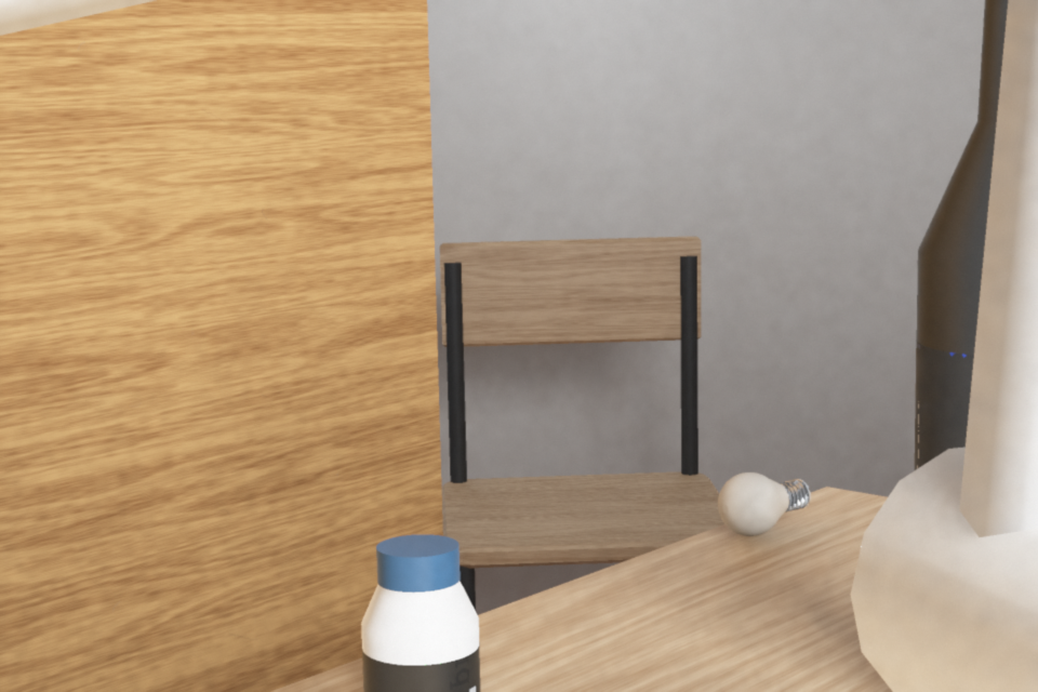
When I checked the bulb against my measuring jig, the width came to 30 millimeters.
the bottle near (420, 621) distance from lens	627 millimeters
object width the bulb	30 millimeters
